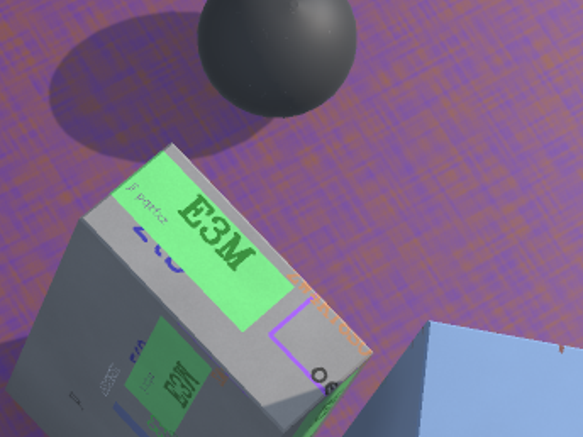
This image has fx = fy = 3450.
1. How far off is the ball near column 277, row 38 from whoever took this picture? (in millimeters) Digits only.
1194
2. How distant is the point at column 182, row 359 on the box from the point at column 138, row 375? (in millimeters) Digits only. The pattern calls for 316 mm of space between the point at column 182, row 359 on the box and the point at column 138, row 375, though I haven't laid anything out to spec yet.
38
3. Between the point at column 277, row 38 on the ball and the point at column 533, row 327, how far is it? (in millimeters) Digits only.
142
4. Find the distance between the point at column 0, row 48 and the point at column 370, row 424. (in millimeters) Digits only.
243
